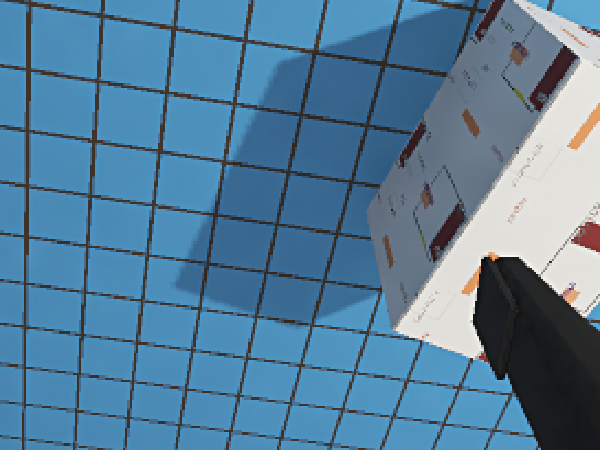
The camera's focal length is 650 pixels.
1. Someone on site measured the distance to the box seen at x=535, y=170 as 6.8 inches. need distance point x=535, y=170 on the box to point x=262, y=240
4.8 inches.
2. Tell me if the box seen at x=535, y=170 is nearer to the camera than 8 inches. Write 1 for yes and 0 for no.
1
